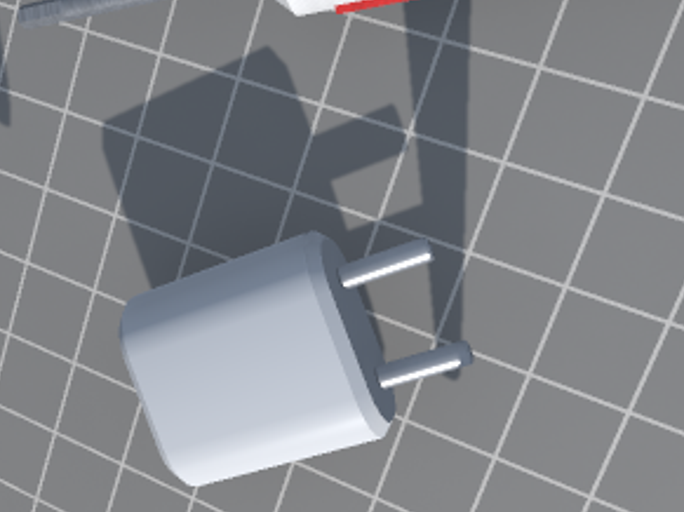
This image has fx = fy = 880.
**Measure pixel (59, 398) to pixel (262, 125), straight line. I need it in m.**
approx. 0.076 meters

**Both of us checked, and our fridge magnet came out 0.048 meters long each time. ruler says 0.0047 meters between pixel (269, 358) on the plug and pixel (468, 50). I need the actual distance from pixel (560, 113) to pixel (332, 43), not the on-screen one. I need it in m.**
approx. 0.042 meters

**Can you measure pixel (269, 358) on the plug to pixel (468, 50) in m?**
Roughly 0.065 meters. The 0.0047 meters figure must have the wrong number or unit.

